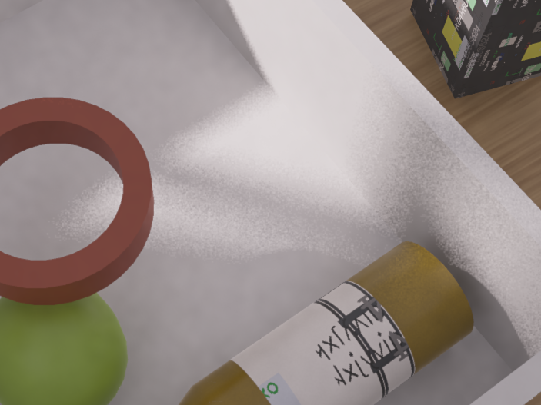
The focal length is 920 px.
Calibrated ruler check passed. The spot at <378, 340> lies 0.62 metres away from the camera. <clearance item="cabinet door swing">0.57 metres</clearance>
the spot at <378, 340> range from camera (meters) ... 0.62
